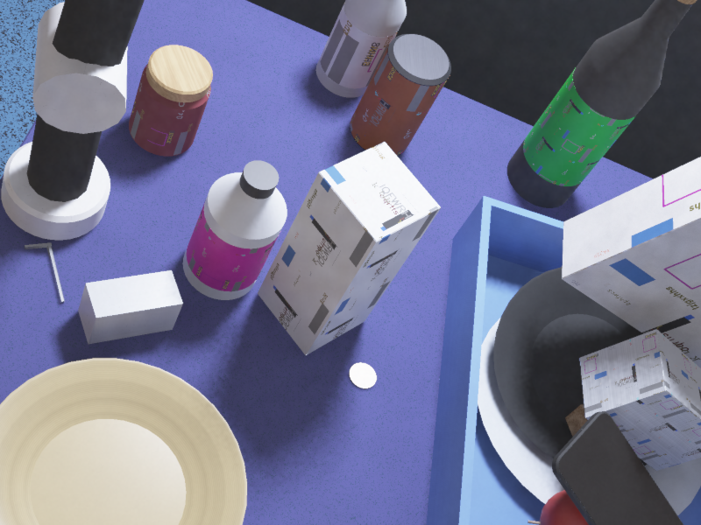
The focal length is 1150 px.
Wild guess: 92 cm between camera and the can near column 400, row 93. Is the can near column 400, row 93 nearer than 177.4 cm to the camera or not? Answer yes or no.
yes
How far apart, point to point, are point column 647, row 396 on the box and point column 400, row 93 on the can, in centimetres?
37.5 cm
